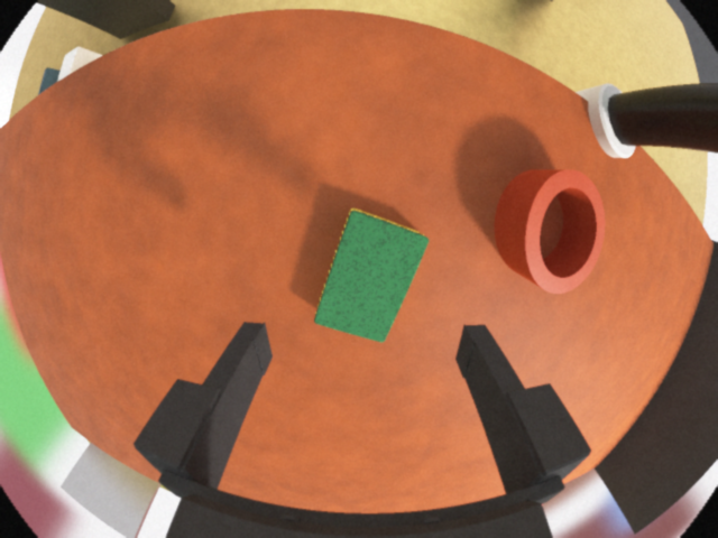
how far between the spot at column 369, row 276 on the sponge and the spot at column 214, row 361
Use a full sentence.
Going straight from the spot at column 369, row 276 on the sponge to the spot at column 214, row 361 covers 19.9 cm.
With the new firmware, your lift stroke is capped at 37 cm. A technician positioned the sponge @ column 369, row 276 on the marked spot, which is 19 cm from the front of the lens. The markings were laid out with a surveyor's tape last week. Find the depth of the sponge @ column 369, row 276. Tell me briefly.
The sponge @ column 369, row 276 sits 19 cm from the camera.
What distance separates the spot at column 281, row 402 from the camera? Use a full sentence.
The depth of the spot at column 281, row 402 is 26 cm.
